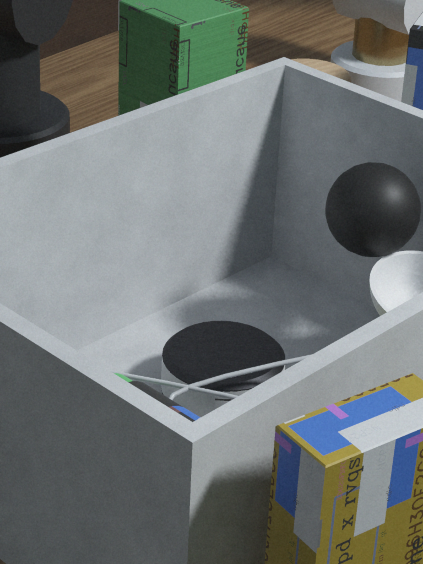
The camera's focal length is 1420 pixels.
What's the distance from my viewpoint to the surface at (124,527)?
0.73 meters
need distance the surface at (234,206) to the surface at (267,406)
0.419 meters
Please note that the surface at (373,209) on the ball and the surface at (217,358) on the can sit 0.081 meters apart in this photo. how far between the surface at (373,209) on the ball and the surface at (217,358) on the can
0.081 meters
